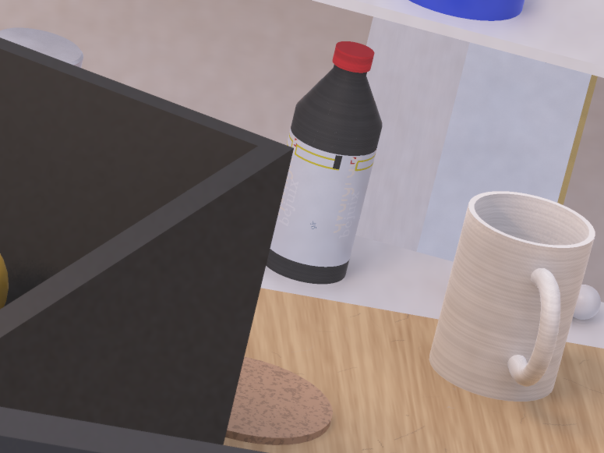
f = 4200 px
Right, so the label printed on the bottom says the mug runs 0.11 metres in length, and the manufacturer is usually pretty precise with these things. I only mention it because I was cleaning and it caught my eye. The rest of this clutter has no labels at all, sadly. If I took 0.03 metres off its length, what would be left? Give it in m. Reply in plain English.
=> That comes to 0.08 metres.
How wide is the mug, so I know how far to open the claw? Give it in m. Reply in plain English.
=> 0.07 metres wide.
